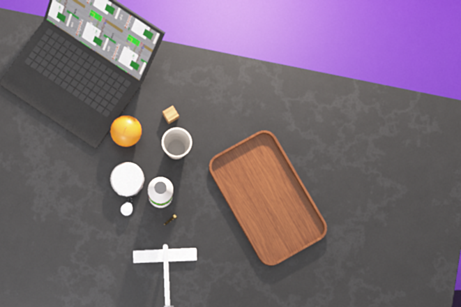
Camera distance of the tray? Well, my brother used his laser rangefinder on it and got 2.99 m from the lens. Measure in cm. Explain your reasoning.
Distance ~ 299.0 cm, as given
Answer: 299.0 cm
